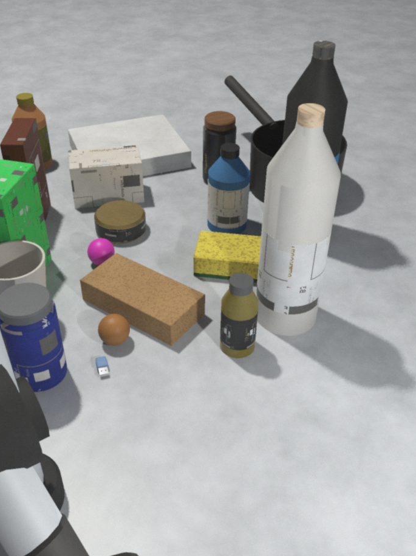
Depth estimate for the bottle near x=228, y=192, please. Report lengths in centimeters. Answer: 99
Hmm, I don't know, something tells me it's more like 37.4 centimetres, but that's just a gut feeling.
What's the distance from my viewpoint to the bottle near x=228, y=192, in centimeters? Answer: 99
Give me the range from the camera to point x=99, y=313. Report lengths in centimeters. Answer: 89
